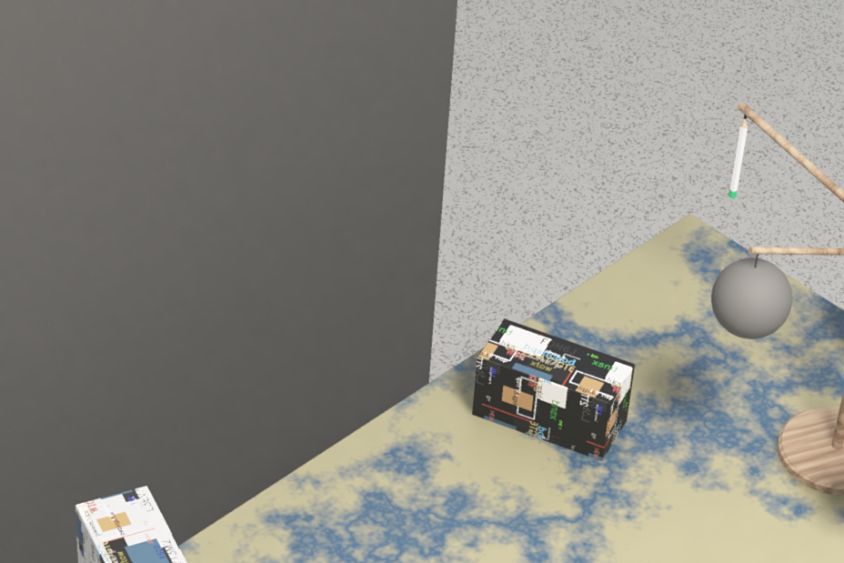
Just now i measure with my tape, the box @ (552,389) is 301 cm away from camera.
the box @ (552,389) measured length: 18 cm
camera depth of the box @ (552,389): 301 cm
